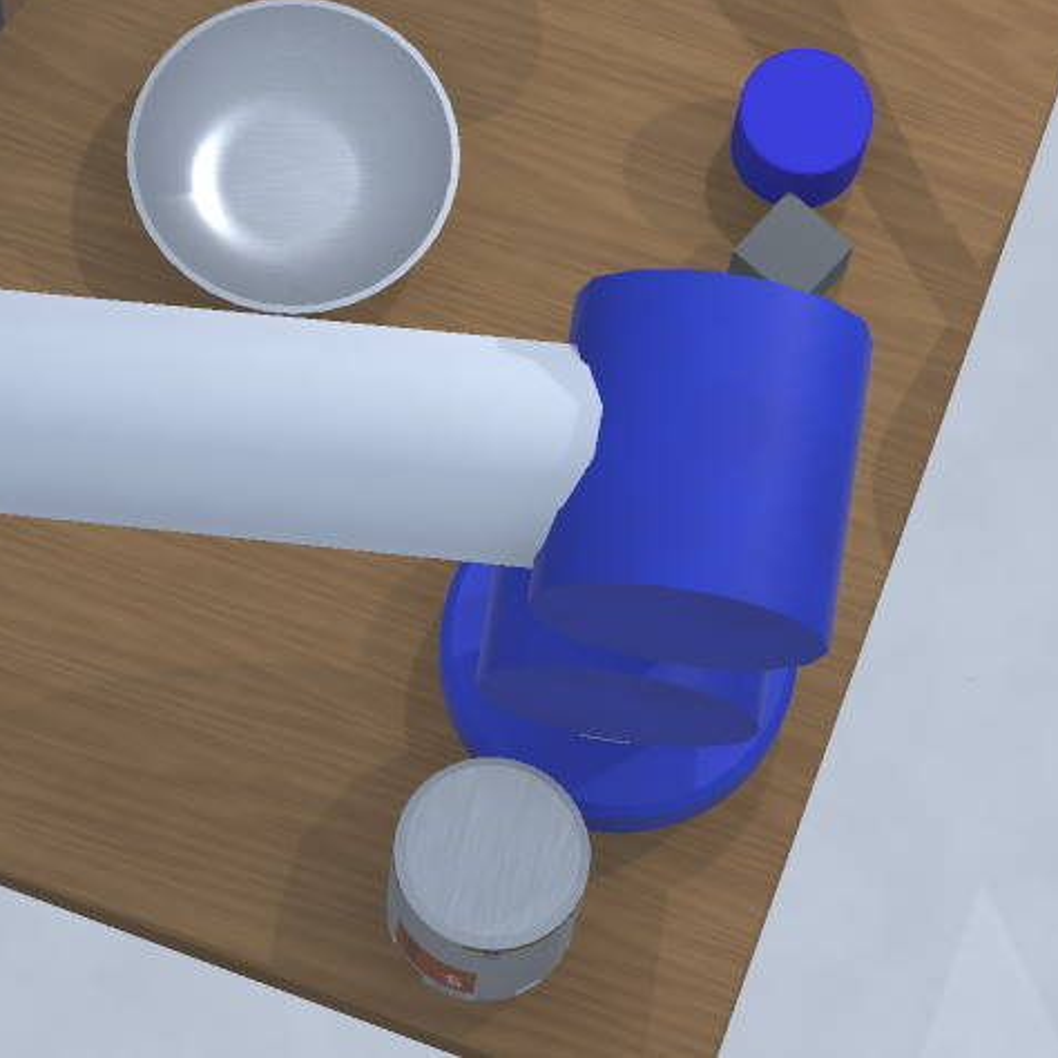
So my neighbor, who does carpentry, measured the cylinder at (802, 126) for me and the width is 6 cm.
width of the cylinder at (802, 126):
6 cm.
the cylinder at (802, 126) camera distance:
305 cm.
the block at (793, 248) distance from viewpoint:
305 cm.
